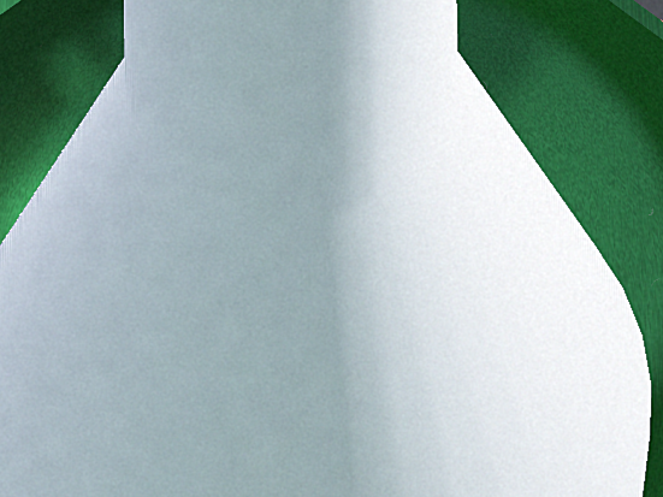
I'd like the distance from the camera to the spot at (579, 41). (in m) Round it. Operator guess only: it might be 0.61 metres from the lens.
0.62 metres.
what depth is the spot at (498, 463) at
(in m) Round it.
0.36 metres.
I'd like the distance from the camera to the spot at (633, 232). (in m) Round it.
0.62 metres.
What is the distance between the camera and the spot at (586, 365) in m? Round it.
0.37 metres.
